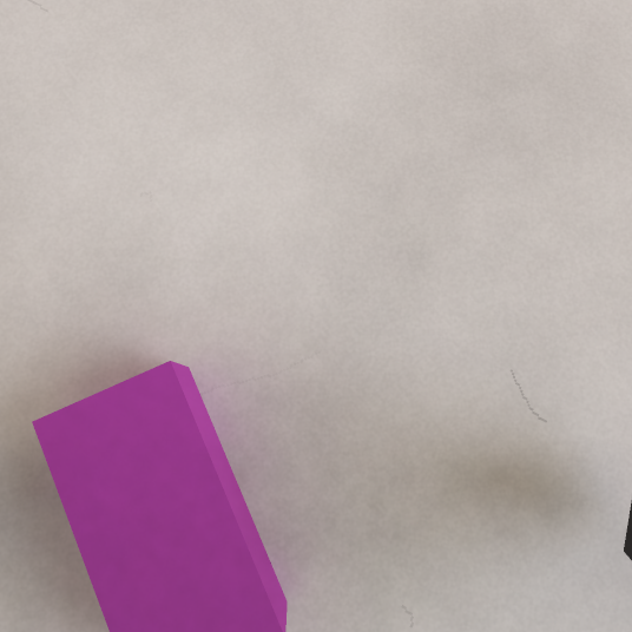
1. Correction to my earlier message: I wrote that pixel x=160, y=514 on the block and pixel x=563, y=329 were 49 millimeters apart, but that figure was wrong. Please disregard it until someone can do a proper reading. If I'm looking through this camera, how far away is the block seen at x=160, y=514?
About 81 millimeters.
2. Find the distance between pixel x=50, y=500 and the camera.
About 95 millimeters.
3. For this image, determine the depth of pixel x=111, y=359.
About 99 millimeters.
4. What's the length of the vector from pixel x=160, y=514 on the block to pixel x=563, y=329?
About 77 millimeters.
